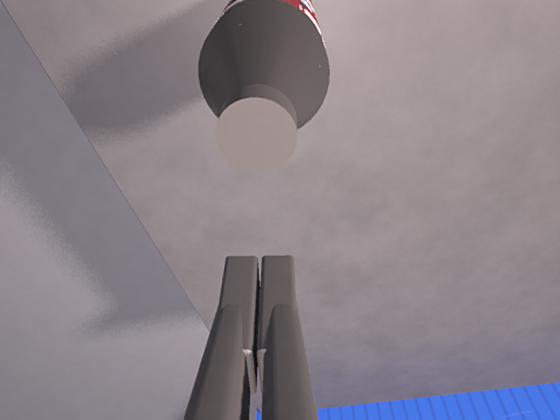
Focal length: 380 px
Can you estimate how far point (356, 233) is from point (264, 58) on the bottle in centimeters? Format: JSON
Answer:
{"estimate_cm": 31.5}
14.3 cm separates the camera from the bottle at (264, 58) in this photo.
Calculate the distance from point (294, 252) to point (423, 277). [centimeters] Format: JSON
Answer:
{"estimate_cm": 15.9}
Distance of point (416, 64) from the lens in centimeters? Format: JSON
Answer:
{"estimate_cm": 30}
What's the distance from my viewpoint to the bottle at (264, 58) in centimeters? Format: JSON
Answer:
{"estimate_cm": 14.3}
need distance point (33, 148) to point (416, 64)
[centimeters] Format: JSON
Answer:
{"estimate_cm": 128.5}
